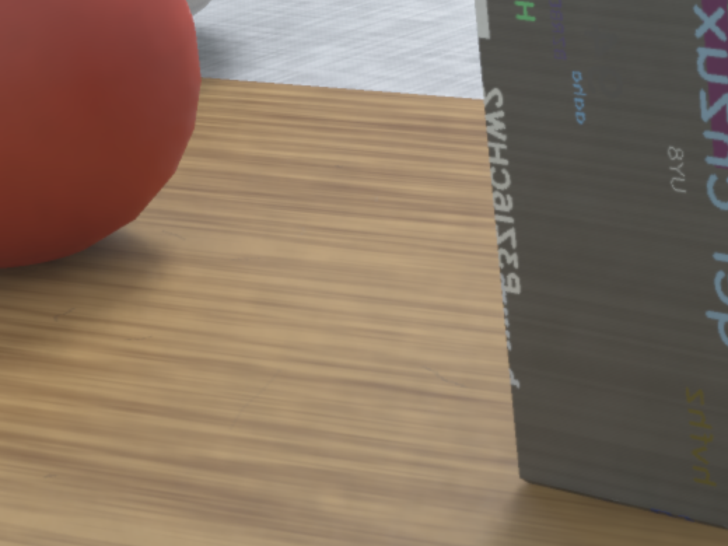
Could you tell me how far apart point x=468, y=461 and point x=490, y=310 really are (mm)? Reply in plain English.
A string stretched from point x=468, y=461 to point x=490, y=310 would measure 67mm.
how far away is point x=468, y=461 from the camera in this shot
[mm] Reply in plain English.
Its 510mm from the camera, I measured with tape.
Seen from the camera, point x=468, y=461 lies at a depth of 510mm.
